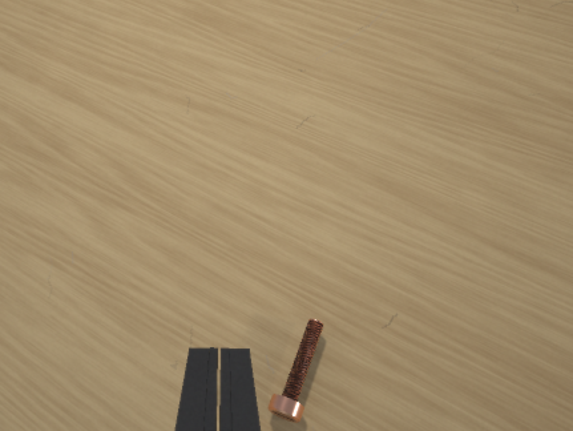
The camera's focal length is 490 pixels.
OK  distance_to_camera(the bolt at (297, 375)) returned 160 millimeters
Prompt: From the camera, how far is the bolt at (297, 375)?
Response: Seen from the camera, the bolt at (297, 375) lies at a depth of 160 millimeters.

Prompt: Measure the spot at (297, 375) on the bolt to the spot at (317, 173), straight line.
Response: From the spot at (297, 375) on the bolt to the spot at (317, 173) it is 88 millimeters.

